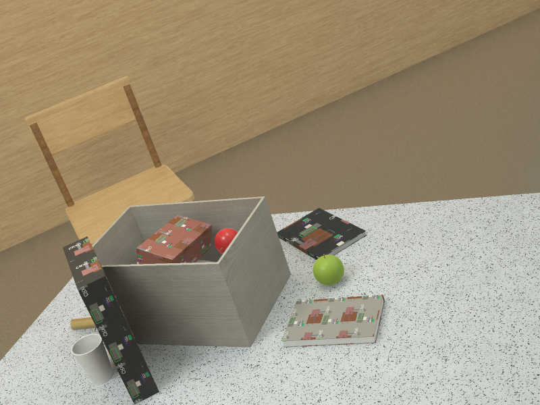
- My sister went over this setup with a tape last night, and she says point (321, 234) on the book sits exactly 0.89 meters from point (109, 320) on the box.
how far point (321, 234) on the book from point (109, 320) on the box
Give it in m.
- 0.89 meters
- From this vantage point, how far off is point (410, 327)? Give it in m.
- Roughly 2.15 meters
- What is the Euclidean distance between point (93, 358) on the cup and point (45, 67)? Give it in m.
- Roughly 3.43 meters
